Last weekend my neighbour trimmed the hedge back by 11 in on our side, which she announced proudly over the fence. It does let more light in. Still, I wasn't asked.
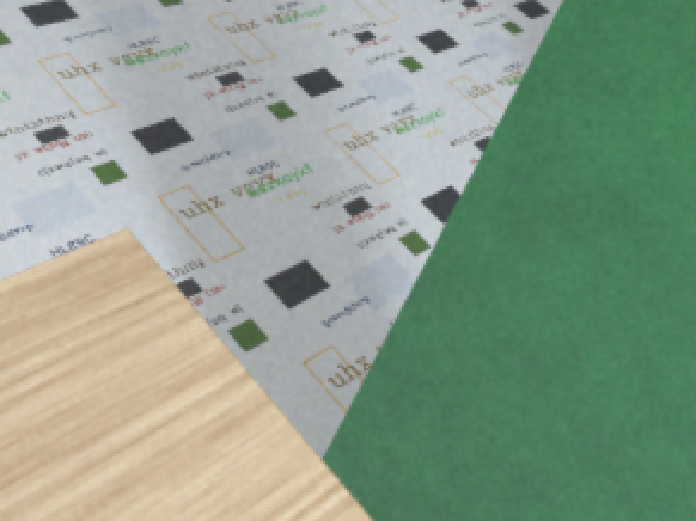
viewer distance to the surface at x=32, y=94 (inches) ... 65
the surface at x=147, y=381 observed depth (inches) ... 16
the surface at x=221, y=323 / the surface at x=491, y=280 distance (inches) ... 29
